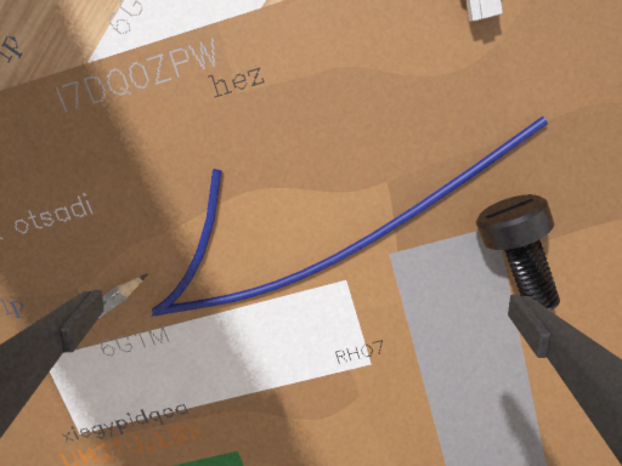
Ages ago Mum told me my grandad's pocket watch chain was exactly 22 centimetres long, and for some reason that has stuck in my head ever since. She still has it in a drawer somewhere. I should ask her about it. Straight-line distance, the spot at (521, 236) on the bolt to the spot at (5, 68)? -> It's about 23.2 centimetres.
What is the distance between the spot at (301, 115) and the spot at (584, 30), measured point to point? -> 12.2 centimetres or so.
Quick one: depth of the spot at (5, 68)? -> Looks like 25.3 centimetres.
